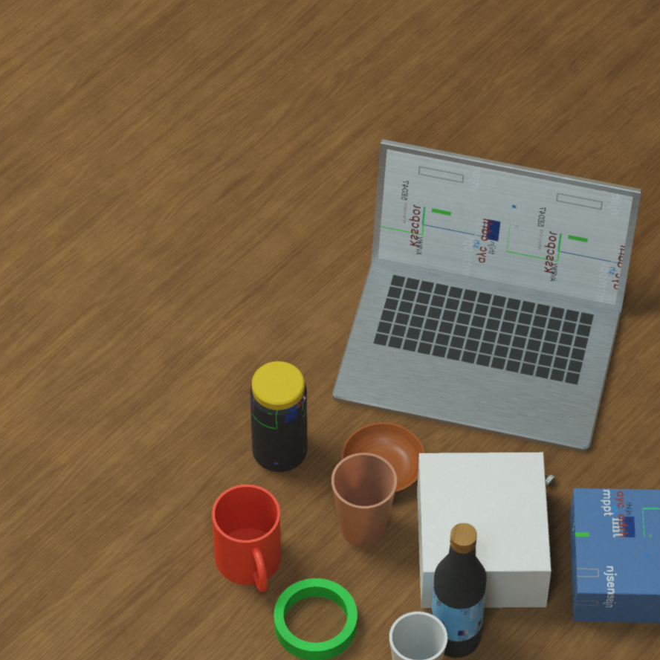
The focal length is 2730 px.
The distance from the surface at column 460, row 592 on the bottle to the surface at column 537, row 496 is 0.2 metres.
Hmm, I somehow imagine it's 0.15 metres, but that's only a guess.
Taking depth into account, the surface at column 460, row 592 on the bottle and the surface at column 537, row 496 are 0.2 metres apart.
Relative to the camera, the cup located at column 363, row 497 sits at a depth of 3.32 metres.
